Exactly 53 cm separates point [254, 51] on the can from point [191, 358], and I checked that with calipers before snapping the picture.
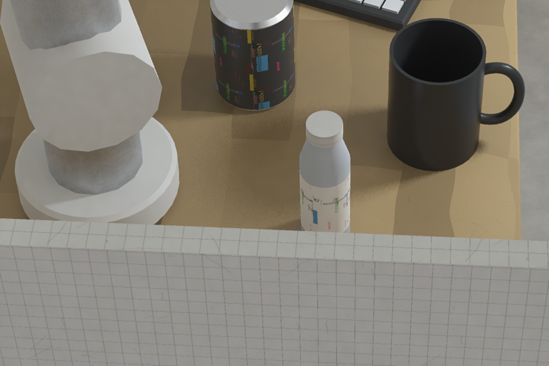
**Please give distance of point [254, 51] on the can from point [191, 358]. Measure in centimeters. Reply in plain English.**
It comes to 53 centimetres.

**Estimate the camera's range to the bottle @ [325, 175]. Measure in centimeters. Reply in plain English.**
146.7 centimetres from the camera.

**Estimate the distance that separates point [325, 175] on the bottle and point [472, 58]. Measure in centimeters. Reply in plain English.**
It comes to 20.5 centimetres.

